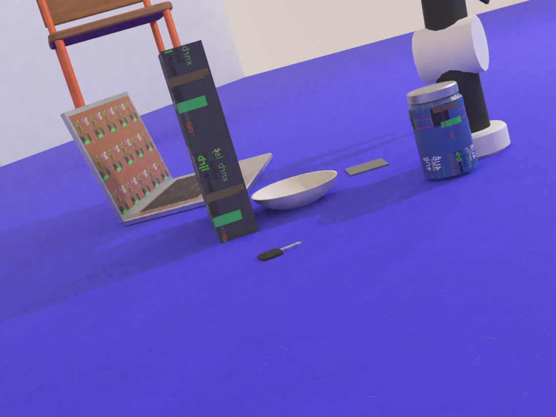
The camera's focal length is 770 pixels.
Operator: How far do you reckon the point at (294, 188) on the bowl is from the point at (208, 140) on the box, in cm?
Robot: About 22.1 centimeters.
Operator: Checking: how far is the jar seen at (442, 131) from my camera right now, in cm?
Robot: Close to 98.8 centimeters.
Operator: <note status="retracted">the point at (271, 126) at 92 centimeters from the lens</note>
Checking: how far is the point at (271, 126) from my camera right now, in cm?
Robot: That's 222.2 centimeters.
